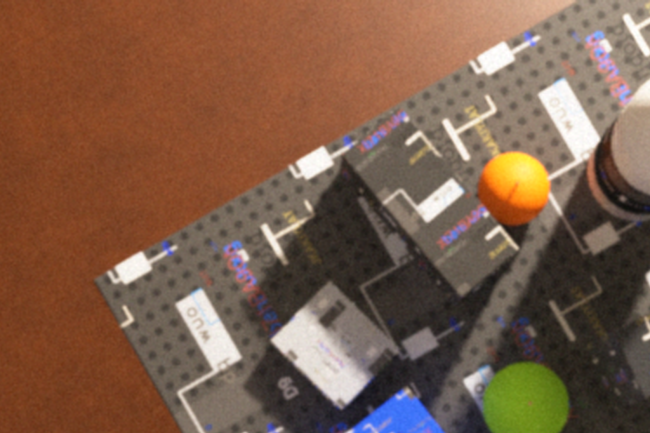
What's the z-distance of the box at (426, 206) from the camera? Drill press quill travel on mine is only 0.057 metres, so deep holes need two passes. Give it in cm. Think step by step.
True size ≈ 7.8 cm
Edge pixels: (393, 234), (460, 178)
Apparent size = √((460 − 393)² + (234 − 178)²) = 87 px
Focal length ≈ 2200 px
Depth = focal length × true size / apparent size = 2200 × 7.8 / 87 = 197.2 cm
